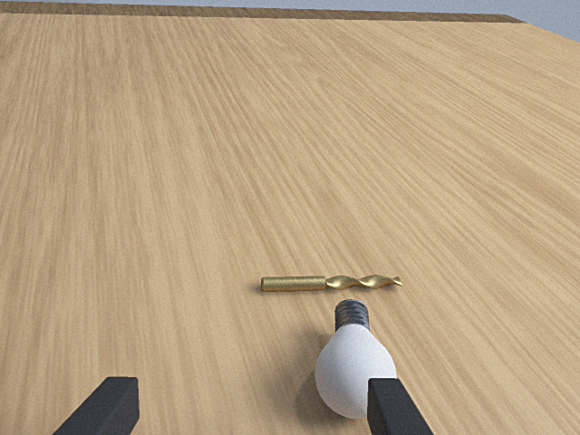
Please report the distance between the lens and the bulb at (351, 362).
~152 millimeters

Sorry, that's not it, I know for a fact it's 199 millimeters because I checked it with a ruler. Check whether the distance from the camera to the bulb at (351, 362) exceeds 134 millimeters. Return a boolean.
true

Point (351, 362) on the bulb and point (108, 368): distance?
~121 millimeters

